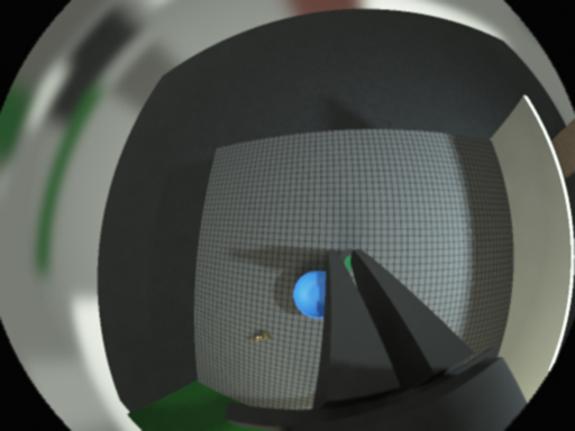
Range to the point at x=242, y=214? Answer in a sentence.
The distance between the lens and the point at x=242, y=214 is 26.7 inches.
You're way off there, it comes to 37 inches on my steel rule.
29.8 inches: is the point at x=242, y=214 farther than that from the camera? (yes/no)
yes
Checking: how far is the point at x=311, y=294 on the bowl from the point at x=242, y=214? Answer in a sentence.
Taking depth into account, the point at x=311, y=294 on the bowl and the point at x=242, y=214 are 20.1 inches apart.
